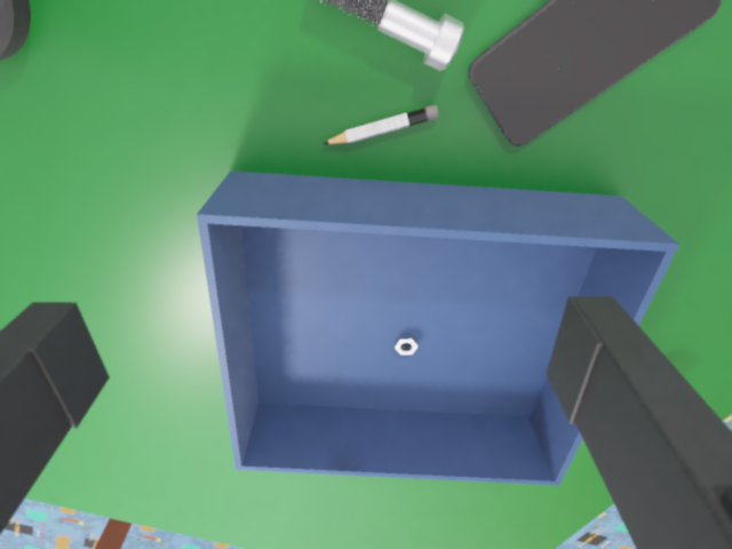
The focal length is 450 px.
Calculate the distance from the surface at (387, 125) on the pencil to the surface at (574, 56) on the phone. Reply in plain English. About 5.3 in.
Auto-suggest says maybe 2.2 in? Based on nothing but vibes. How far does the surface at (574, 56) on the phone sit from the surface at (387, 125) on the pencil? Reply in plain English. My estimate is 5.3 in.
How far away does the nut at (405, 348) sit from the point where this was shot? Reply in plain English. Its depth is about 17.5 in.
